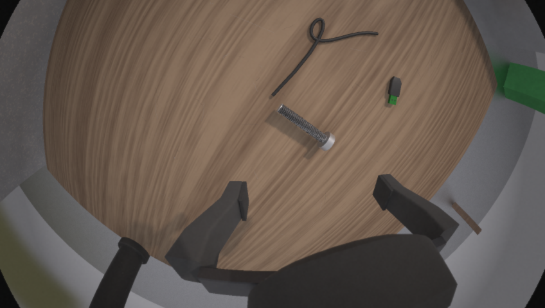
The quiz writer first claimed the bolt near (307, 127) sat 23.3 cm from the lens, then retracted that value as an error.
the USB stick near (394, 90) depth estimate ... 19.3 cm.
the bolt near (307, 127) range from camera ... 20.4 cm.
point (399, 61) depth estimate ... 18.3 cm.
